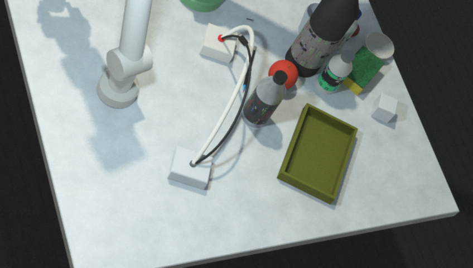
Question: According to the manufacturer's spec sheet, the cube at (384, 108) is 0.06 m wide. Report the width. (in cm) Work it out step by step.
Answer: True size: about 6.0 cm (as stated)
Answer: 6.0 cm
